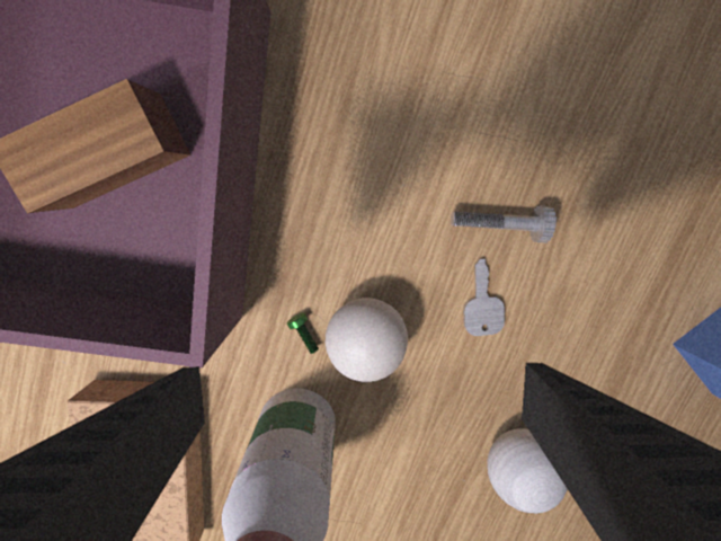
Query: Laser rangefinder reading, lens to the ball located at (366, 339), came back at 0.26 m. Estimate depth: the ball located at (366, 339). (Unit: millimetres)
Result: 260 millimeters
